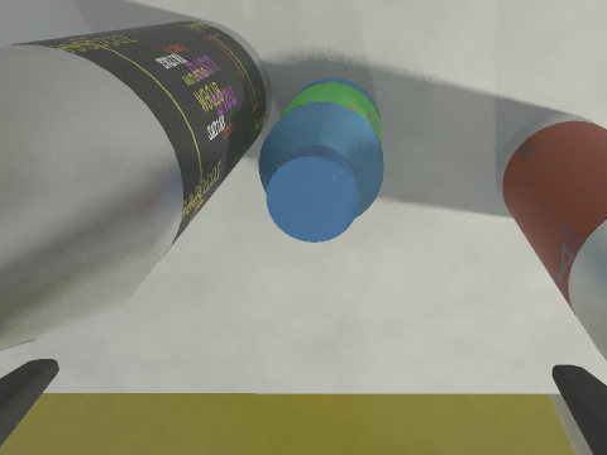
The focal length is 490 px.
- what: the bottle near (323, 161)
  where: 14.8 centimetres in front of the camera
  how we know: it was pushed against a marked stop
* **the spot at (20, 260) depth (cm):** 8.7
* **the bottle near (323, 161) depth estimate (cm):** 14.8
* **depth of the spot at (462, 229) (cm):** 25.6
